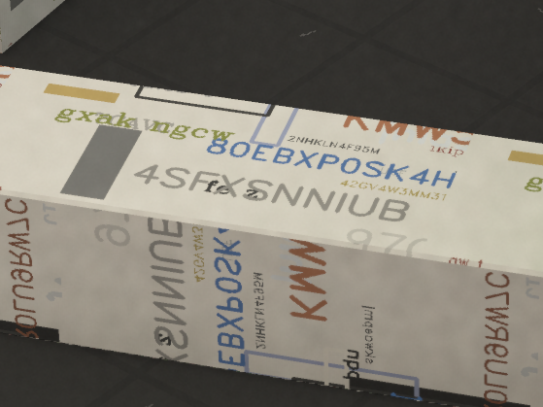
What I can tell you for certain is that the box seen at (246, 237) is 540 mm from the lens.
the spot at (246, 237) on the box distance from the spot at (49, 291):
36 mm.
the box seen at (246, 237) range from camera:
540 mm.
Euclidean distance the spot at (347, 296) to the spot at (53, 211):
46 mm.
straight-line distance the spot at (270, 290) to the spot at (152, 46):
97 mm.
